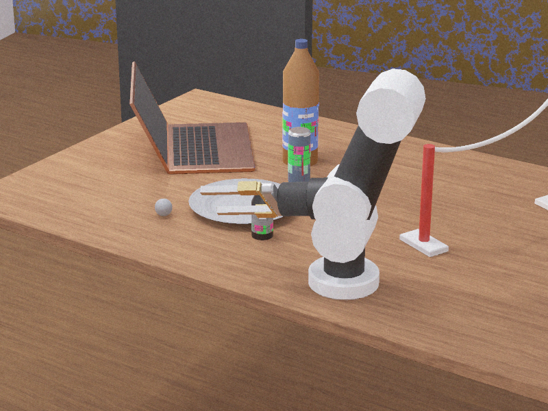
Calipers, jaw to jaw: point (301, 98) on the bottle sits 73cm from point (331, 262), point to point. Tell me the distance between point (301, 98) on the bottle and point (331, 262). 73cm
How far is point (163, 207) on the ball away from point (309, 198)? 54cm
